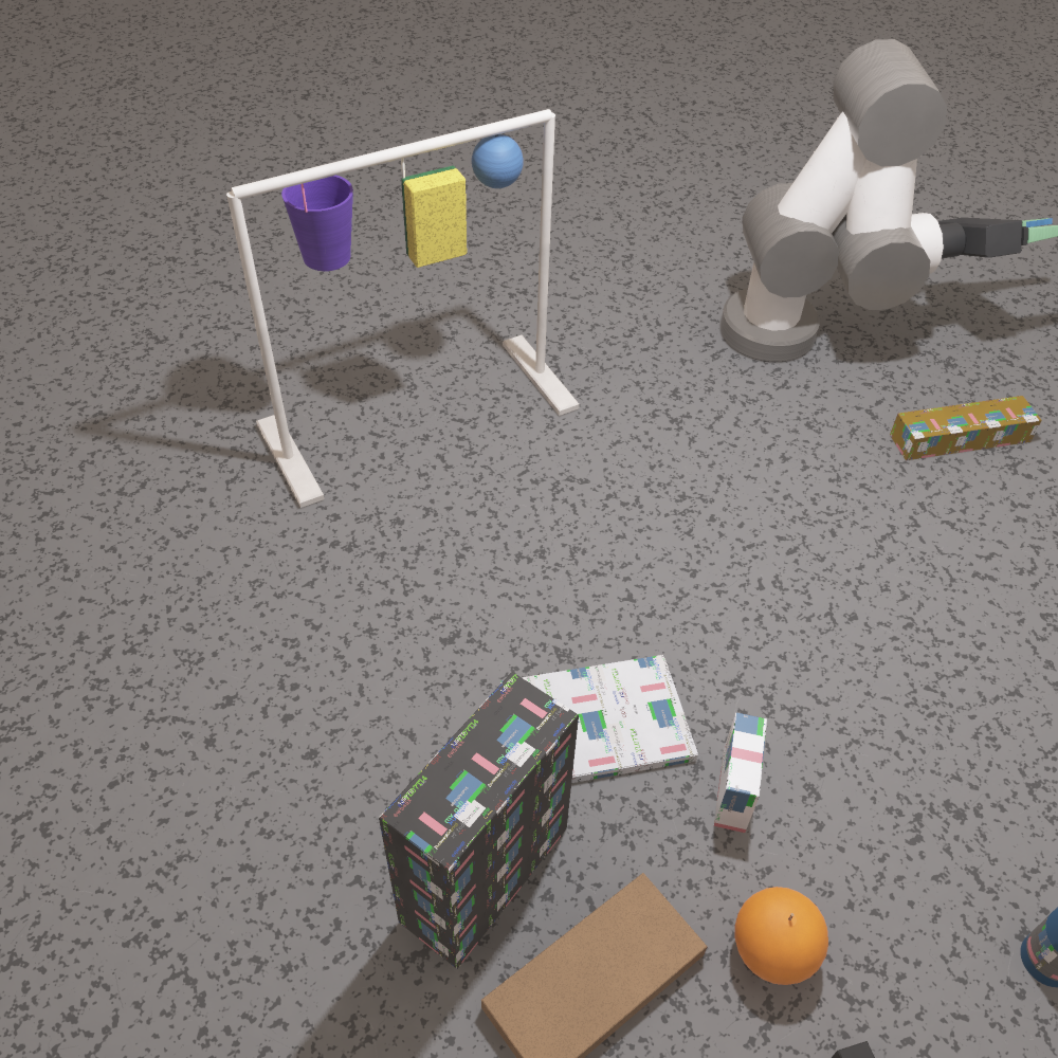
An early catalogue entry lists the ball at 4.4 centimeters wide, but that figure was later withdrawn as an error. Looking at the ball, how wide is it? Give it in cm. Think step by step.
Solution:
Depth: about 114.2 cm
Opposite edges: (472, 161), (523, 161)
Size in pixels = 523 - 472 = 51 px
Focal length: about 1060 px
True size = depth * size in pixels / focal length = 114.2 * 51 / 1060 = 5.5 cm
